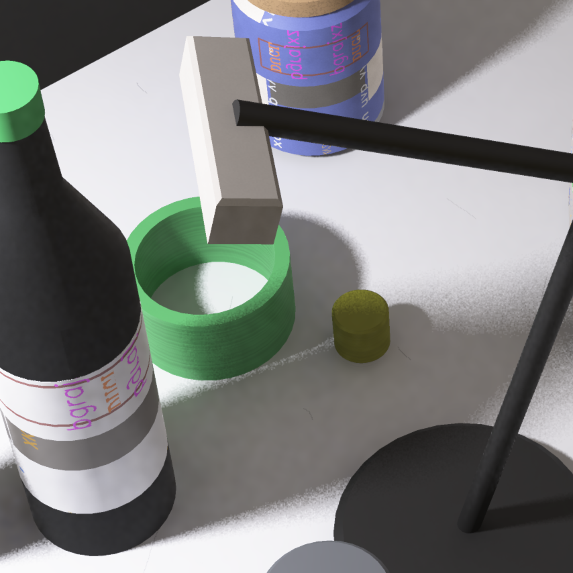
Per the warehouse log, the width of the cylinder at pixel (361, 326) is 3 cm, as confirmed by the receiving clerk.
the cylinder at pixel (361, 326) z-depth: 108.6 cm
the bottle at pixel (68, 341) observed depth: 89.7 cm
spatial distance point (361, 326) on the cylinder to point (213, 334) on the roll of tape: 7.9 cm
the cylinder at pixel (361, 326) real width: 3 cm
